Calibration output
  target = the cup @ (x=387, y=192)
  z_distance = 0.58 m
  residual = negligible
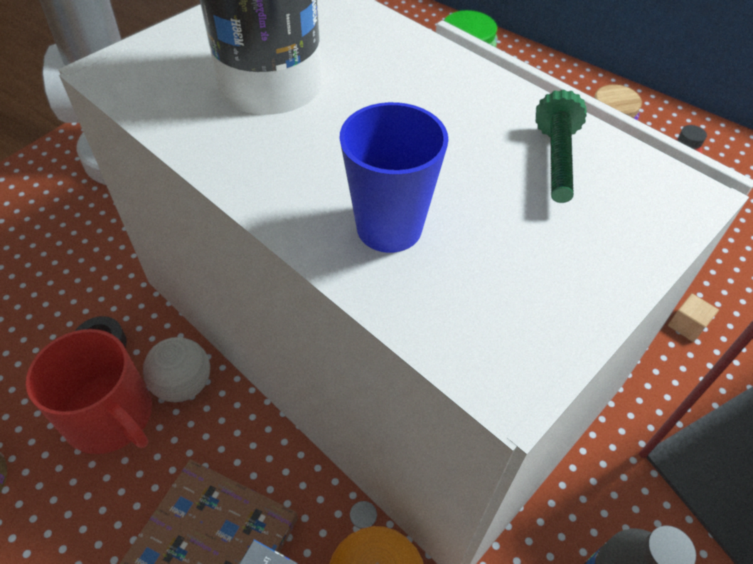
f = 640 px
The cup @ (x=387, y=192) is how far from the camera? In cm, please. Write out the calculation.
Depth = 58.0 cm (as stated)
No estimate is needed, so the answer is 58.0 cm.
